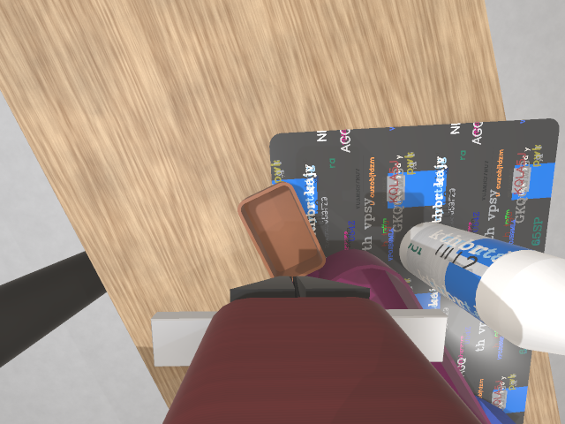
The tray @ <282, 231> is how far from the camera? It's roughly 26.5 cm from the lens.
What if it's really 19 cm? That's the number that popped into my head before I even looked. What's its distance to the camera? Roughly 26.5 cm from the viewpoint.
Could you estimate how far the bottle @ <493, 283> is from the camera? 16.4 cm from the camera.
